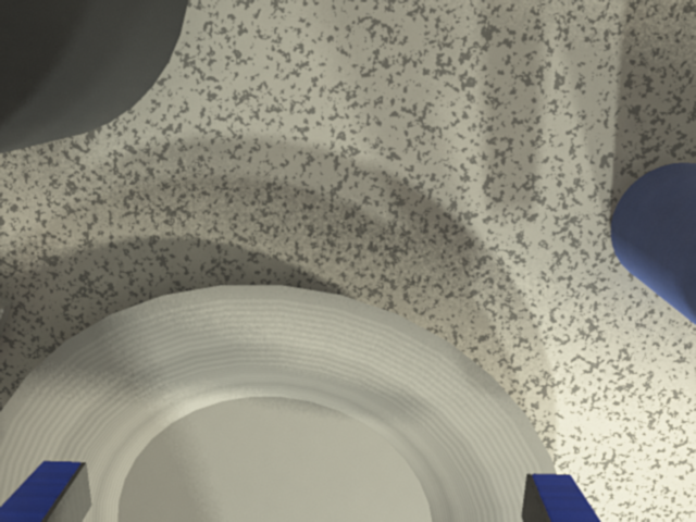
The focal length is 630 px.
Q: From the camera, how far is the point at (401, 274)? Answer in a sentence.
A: The camera is 160 mm from the point at (401, 274).
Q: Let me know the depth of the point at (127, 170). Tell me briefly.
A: Maybe 154 mm.
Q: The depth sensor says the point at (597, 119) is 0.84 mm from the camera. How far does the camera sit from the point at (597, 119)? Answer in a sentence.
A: It looks closer to 147 mm, so I'd double-check that 0.84 mm.
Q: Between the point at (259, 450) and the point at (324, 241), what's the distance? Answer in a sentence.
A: It comes to 61 mm.
